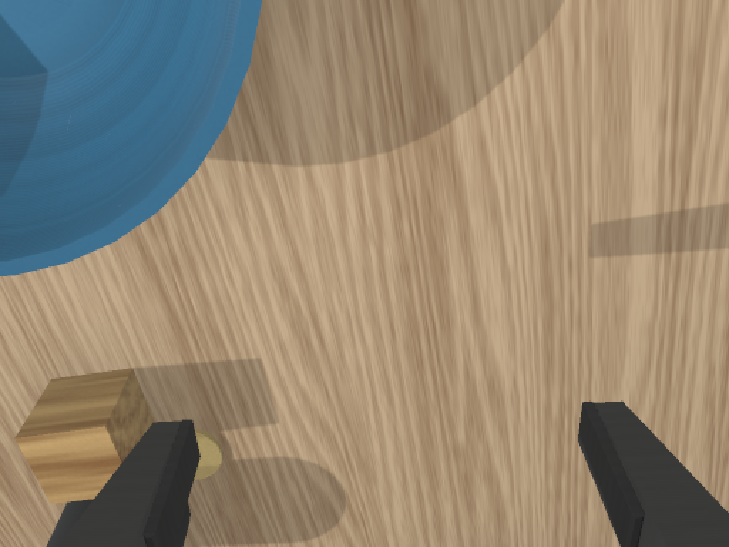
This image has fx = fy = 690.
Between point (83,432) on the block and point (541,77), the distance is 13.2 centimeters.
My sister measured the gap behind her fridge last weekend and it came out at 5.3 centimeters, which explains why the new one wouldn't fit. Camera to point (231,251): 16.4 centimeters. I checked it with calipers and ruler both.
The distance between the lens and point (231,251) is 16.4 centimeters.
